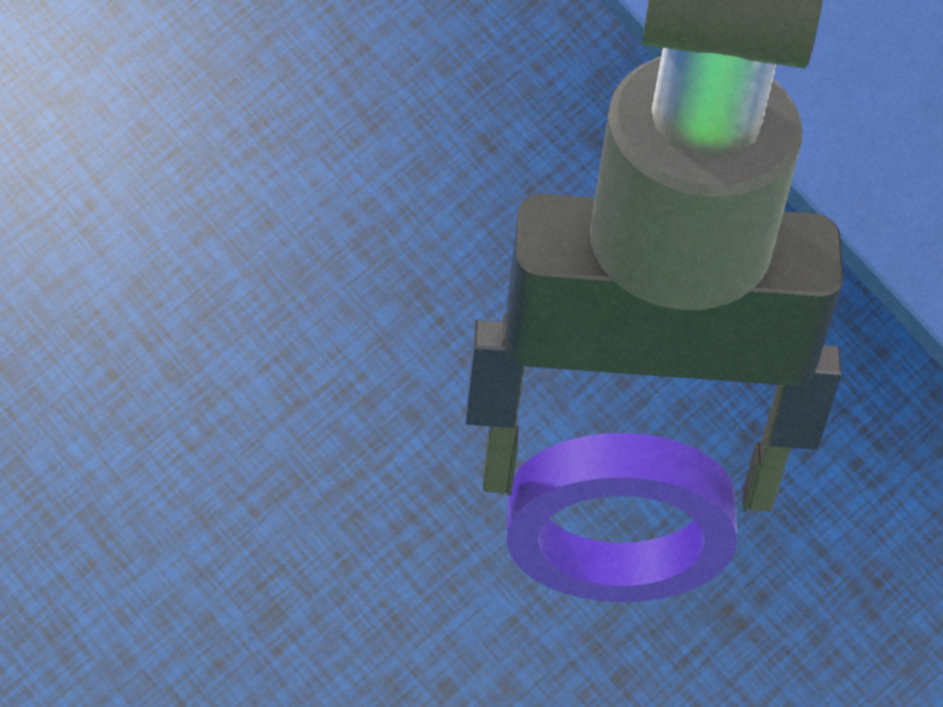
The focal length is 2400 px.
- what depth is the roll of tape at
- 41.7 inches
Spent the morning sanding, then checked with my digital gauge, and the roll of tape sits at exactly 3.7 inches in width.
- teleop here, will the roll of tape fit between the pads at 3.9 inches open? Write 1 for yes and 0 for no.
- 1
